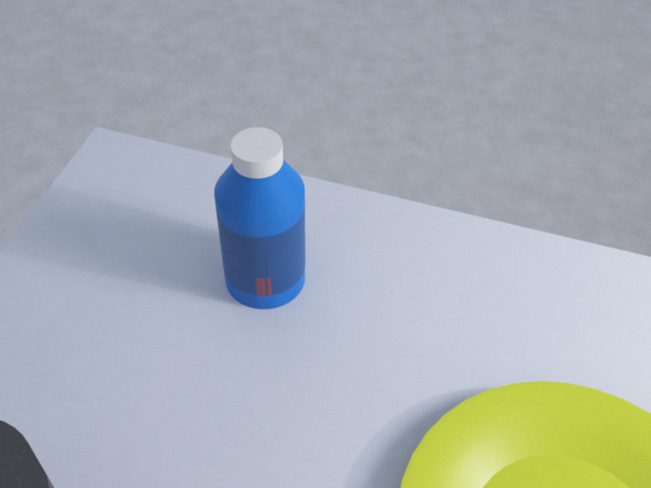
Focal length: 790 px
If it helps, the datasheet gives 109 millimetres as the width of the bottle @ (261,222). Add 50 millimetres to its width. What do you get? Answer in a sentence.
That comes to 159 millimetres.
